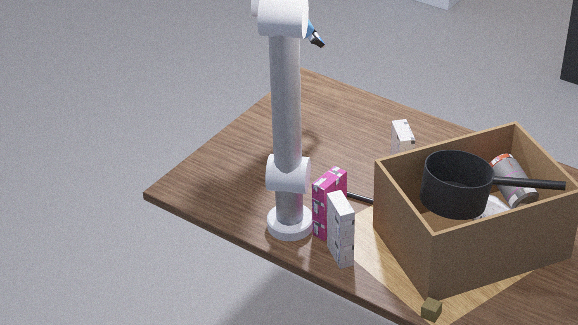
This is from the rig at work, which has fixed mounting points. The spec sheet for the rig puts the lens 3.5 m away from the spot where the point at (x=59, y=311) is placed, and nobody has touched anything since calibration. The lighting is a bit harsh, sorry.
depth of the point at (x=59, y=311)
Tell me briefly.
Relative to the camera, the point at (x=59, y=311) sits at a depth of 3.5 m.
